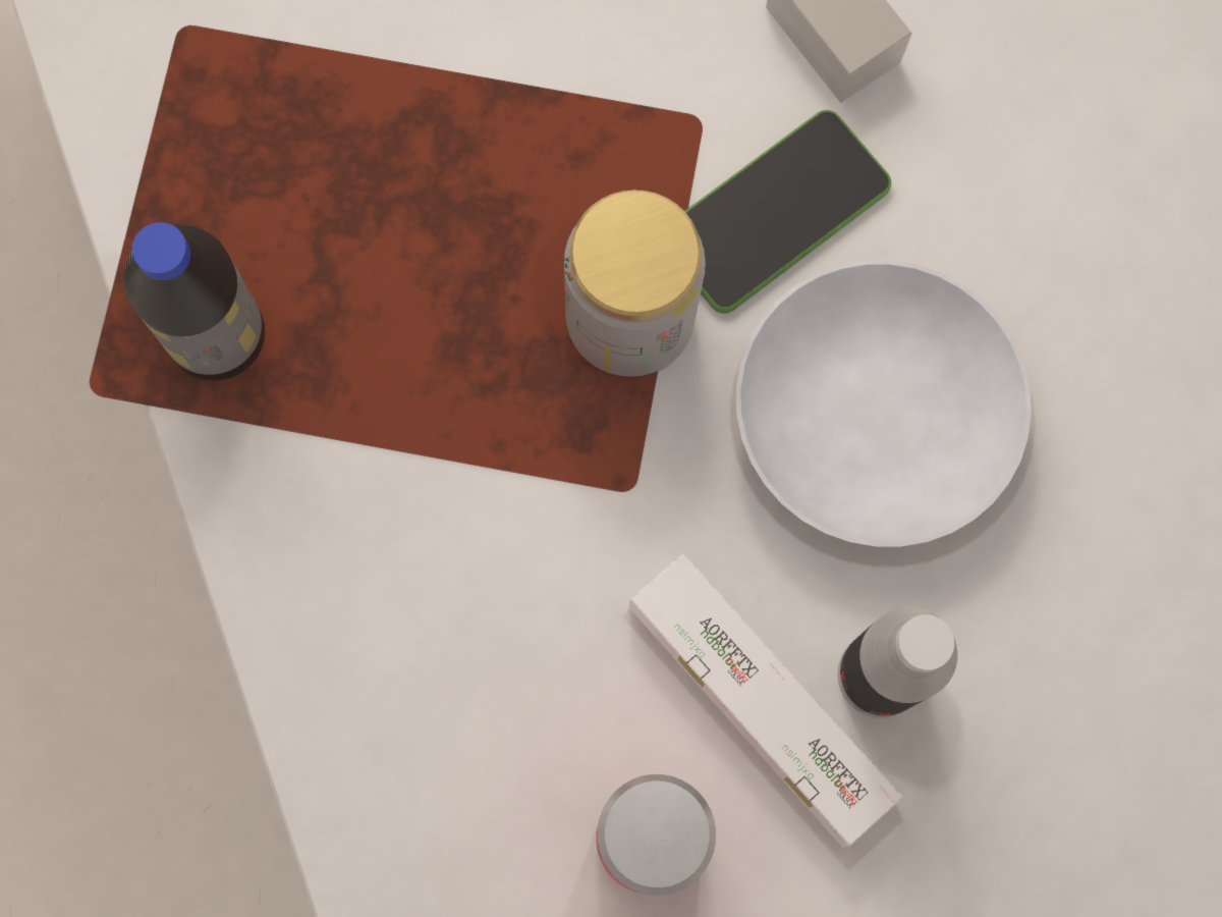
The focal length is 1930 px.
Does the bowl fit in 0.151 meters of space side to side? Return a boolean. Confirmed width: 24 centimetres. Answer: false
